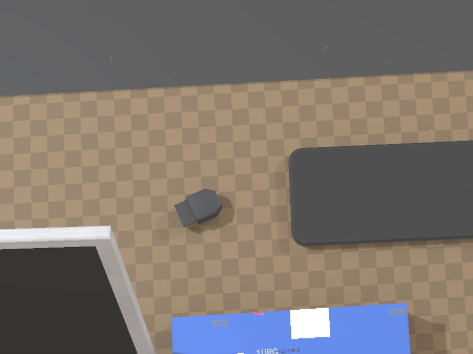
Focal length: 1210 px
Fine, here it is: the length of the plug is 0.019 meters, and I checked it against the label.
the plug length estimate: 0.019 meters
